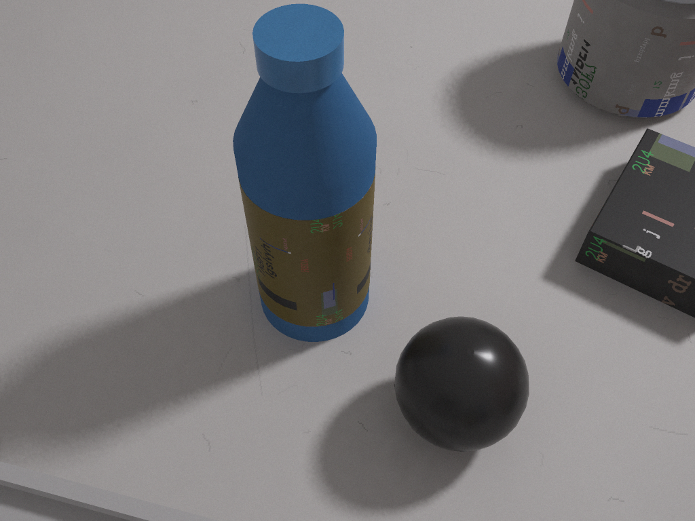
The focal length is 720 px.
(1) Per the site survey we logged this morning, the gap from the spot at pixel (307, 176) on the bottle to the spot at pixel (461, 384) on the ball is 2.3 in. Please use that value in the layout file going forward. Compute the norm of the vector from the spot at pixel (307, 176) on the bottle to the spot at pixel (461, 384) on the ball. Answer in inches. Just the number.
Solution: 2.3
